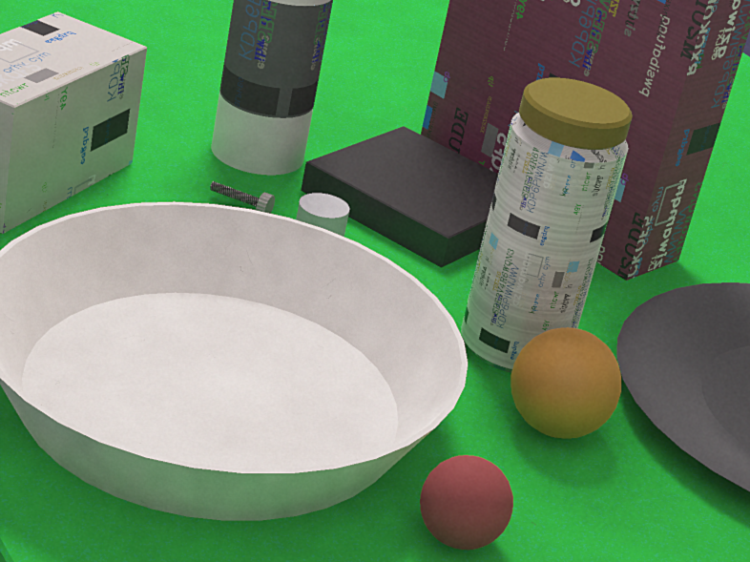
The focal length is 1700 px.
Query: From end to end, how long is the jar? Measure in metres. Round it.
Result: 0.16 m
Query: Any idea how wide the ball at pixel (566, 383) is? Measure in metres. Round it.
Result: 0.05 m
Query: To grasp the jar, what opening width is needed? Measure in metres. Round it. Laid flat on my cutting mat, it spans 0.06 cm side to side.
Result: I think there's been a mix-up: it looks like 0.06 m, not 0.06 cm.
